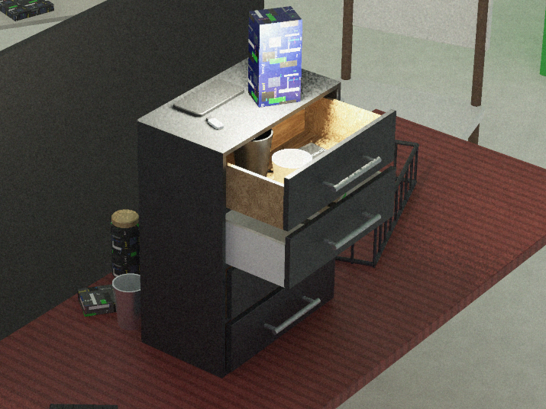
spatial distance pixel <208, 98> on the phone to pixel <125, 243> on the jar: 1.5 feet.
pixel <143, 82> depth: 15.6 feet.
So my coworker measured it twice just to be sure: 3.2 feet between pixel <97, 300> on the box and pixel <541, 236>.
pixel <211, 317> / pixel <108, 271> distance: 3.3 feet.
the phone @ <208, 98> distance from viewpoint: 12.3 feet.
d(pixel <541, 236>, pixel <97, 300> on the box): 3.2 feet.
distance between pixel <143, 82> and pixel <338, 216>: 3.5 feet.
